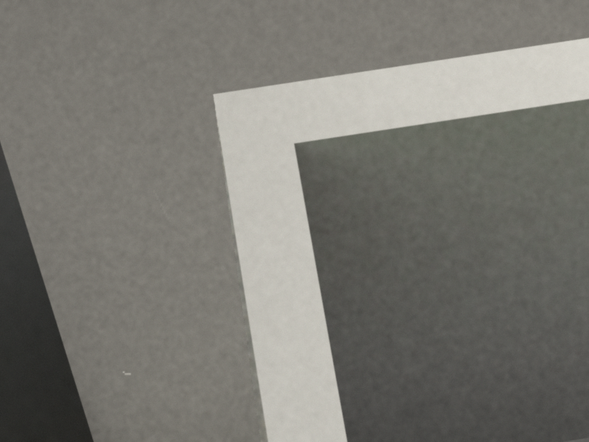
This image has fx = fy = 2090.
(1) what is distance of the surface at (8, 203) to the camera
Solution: Around 16 inches.
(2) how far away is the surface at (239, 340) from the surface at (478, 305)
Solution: ~4 inches
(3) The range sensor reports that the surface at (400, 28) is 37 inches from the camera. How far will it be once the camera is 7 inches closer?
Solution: It works out to 30 inches.
